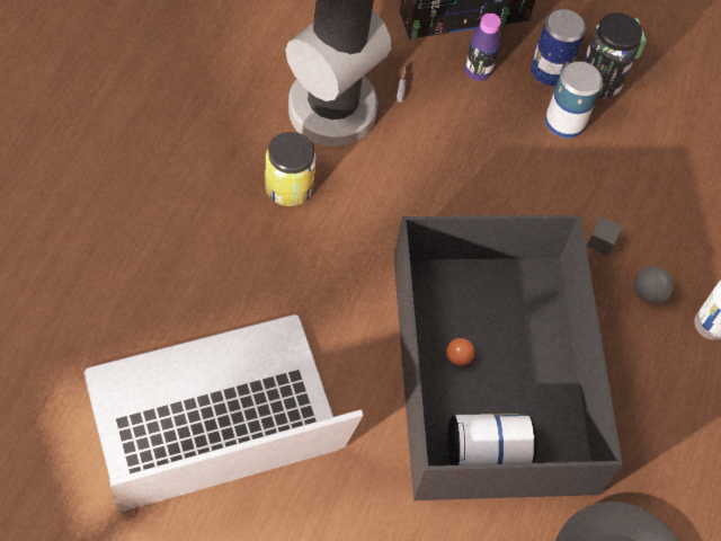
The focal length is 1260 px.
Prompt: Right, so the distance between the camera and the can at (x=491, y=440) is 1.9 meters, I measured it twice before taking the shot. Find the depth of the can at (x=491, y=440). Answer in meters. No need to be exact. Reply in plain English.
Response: 1.9 meters from the camera.

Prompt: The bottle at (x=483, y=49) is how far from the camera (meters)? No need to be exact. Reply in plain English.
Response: 2.3 meters.

